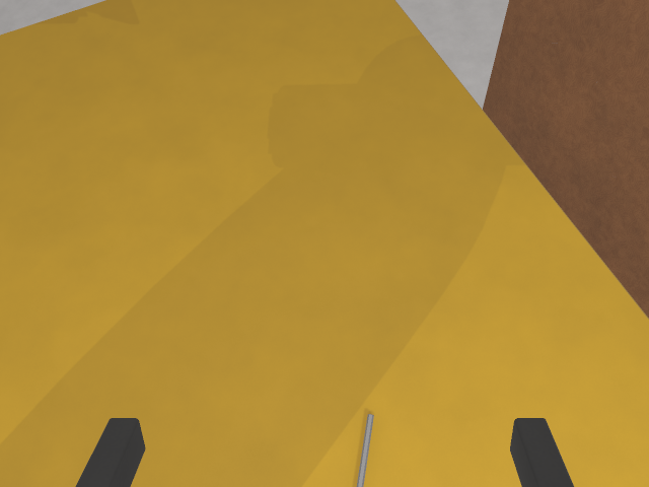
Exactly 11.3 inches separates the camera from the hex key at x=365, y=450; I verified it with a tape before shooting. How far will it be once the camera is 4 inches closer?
7.3 inches.
